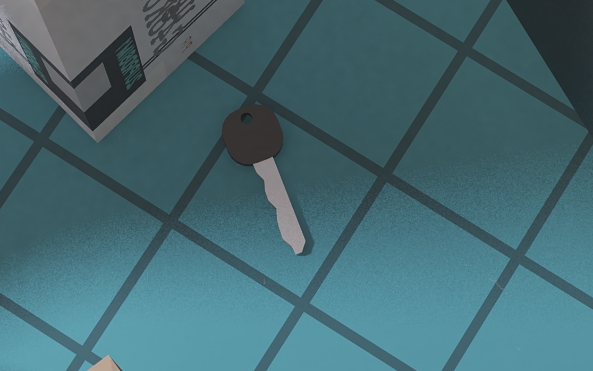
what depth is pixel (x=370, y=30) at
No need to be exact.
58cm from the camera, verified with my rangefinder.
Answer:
58cm
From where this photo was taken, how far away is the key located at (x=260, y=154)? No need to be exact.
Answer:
around 57cm
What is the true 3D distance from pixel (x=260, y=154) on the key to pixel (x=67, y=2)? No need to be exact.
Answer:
around 14cm
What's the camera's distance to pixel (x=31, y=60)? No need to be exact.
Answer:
around 53cm
